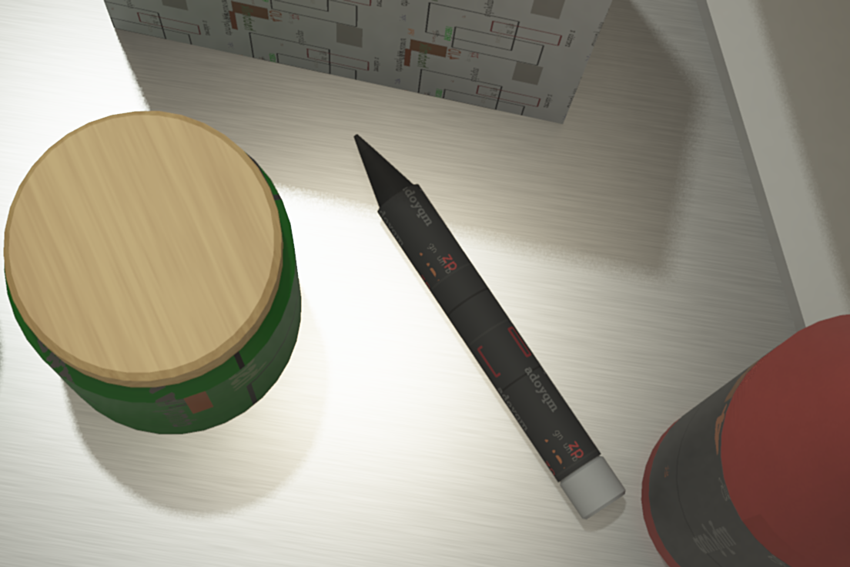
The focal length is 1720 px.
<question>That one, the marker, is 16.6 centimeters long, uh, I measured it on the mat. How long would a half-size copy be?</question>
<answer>8.3 centimeters</answer>
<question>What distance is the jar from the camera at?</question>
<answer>53.6 centimeters</answer>
